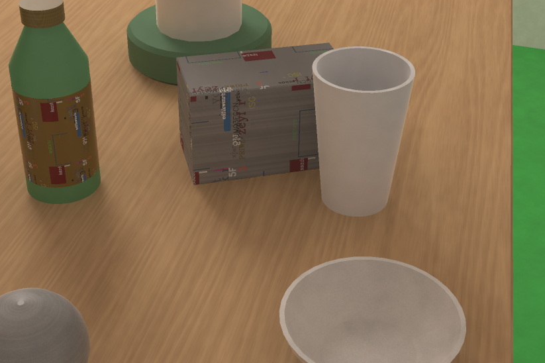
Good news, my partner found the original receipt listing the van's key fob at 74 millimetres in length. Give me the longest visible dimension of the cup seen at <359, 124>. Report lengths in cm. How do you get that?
Distance: about 66.5 cm
Edge pixels: (362, 46), (373, 213)
Size in the image = sqrt((373 - 362)^2 + (213 - 46)^2) = 167 px
Focal length: about 890 px
Physical size = distance * size in the image / focal length = 66.5 * 167 / 890 = 12.5 cm
